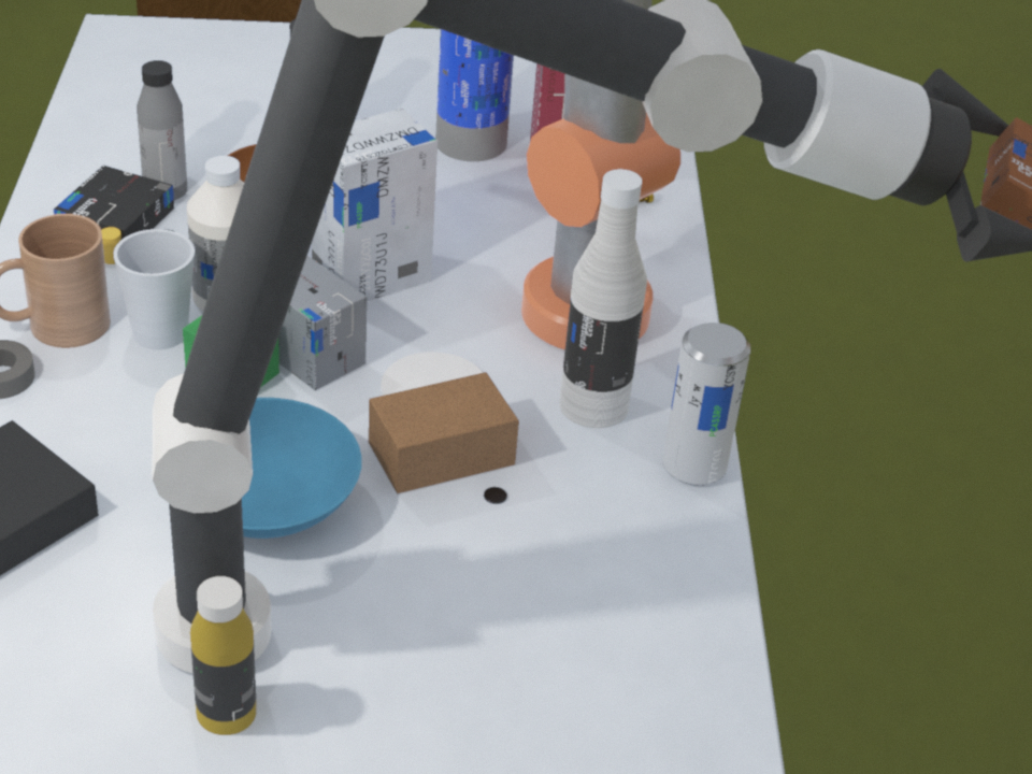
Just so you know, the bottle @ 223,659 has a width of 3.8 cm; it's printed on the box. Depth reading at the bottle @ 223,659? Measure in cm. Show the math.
Physical size ≈ 3.8 cm (from the question)
Edge pixels: (191, 657), (254, 654)
Apparent size = sqrt((254 - 191)^2 + (657 - 654)^2) = 63 px
Focal length ≈ 1740 px
Depth = focal length * physical size / apparent size = 1740 * 3.8 / 63 = 105.0 cm
